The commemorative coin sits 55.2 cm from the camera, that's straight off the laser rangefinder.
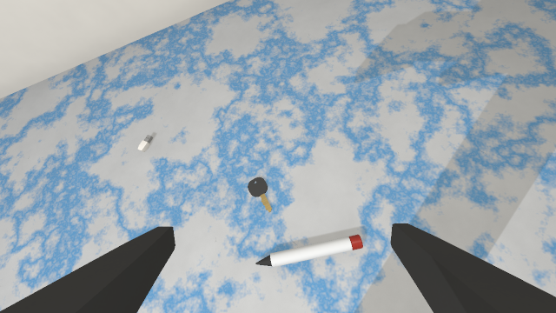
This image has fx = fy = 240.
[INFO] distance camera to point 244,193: 35.4 cm
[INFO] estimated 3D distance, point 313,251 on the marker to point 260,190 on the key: 11 cm
